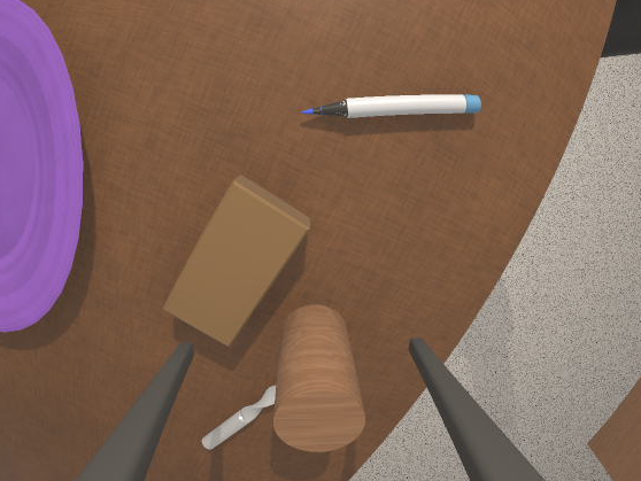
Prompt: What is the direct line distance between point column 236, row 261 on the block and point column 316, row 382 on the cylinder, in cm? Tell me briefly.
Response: About 7.2 cm, straight-line.

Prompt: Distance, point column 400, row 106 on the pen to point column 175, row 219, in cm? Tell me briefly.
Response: 13.6 cm

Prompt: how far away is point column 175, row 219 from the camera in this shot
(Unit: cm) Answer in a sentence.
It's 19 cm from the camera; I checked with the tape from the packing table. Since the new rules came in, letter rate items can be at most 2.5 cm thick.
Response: The answer is 19 cm.

